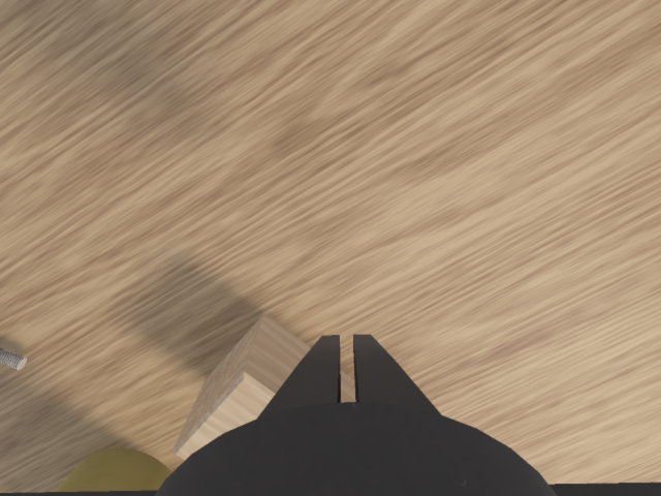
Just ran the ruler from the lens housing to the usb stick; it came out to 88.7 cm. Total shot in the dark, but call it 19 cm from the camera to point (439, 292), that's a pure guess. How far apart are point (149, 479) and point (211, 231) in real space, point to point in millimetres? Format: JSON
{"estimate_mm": 121}
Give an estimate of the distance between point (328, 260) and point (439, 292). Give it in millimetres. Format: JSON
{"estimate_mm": 50}
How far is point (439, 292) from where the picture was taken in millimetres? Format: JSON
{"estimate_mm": 205}
